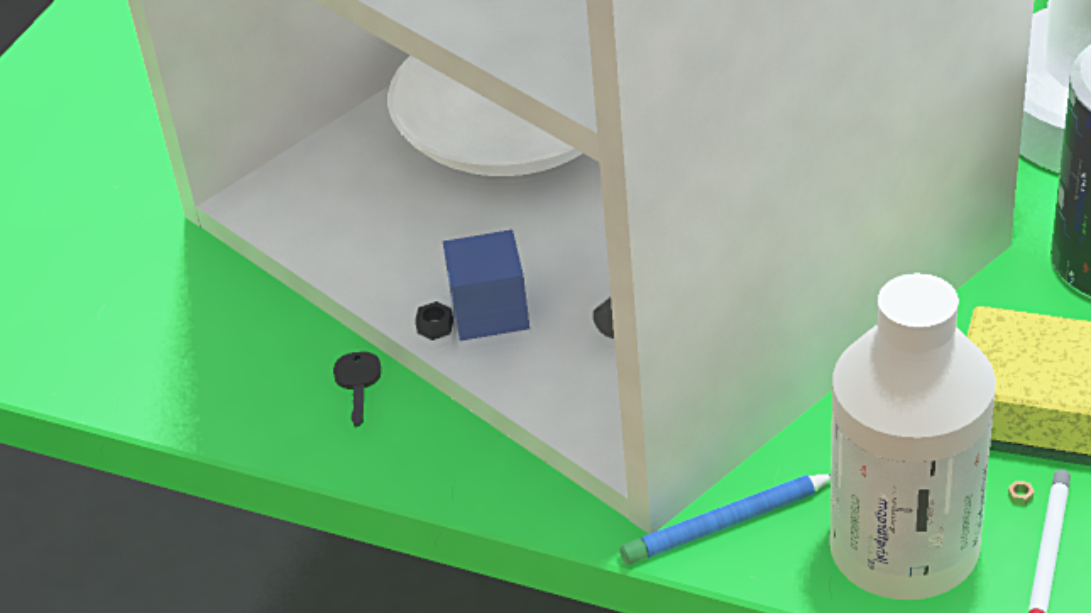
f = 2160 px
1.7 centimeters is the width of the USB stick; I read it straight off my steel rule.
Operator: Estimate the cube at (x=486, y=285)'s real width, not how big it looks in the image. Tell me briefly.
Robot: Looks like 3.4 centimeters.
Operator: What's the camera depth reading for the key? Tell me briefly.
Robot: It's about 101.7 centimeters away.
